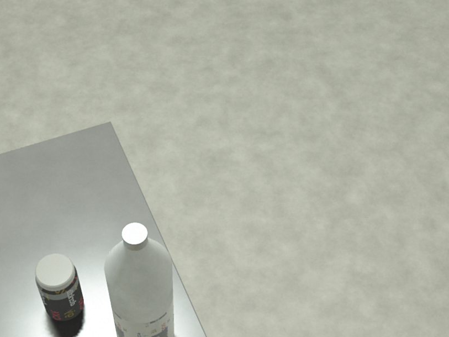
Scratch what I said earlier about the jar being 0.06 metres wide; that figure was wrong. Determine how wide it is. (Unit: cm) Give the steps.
Distance ≈ 107.6 cm
Endpoints: (40, 293), (78, 280)
Apparent span = sqrt((78 - 40)^2 + (293 - 280)^2) = 40 px
Focal length ≈ 720 px
Actual span = distance * apparent span / focal length = 107.6 * 40 / 720 = 6.0 cm
